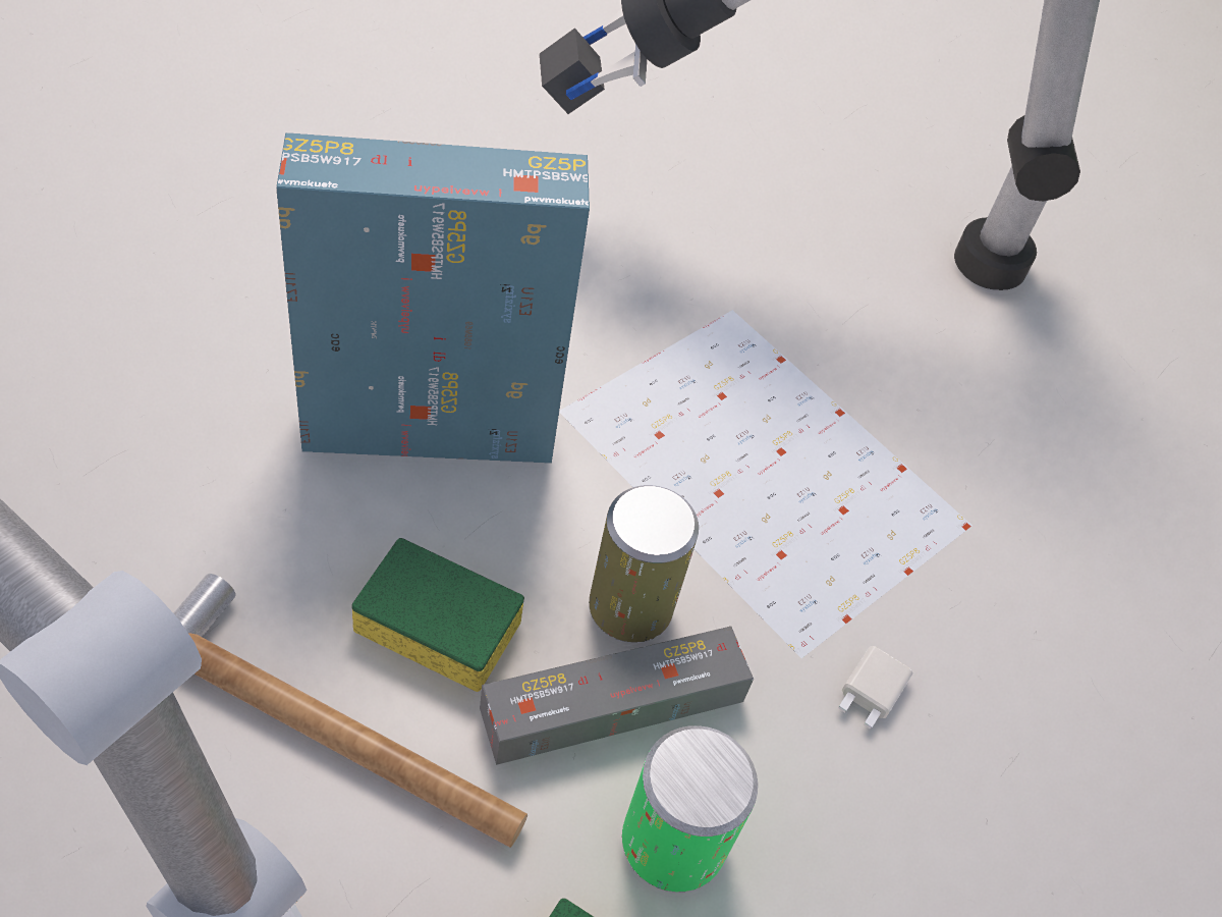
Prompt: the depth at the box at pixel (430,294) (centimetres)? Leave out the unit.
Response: 95.1

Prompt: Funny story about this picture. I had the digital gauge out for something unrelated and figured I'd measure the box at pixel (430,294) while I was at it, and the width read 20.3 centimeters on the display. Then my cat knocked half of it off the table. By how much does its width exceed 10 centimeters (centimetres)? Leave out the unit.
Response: 10.3

